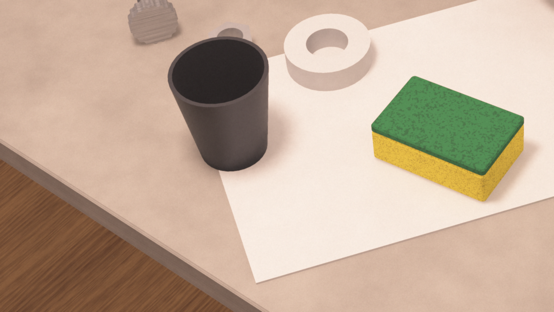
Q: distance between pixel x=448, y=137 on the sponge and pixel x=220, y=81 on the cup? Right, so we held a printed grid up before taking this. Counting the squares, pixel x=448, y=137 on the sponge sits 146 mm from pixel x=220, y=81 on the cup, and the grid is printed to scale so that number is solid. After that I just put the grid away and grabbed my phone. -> 146 mm.
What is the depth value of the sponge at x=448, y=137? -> 776 mm.
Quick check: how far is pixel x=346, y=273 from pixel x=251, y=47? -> 147 mm.
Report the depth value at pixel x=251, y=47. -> 797 mm.
